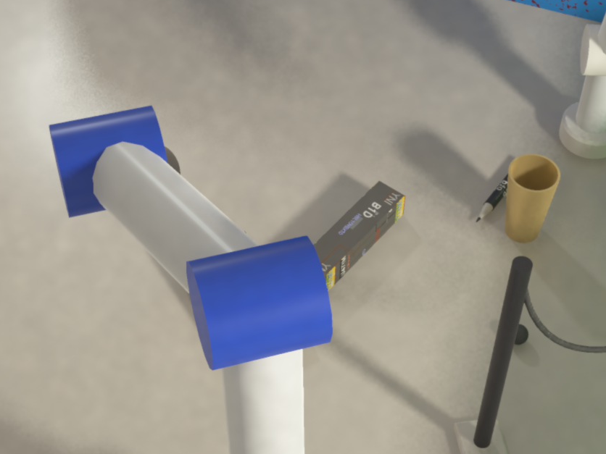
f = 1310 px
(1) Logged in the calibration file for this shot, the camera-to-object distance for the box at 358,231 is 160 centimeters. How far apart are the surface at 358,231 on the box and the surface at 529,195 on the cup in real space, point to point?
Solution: It comes to 21.1 centimeters.
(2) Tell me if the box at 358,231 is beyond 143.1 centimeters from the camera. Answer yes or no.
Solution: Yes
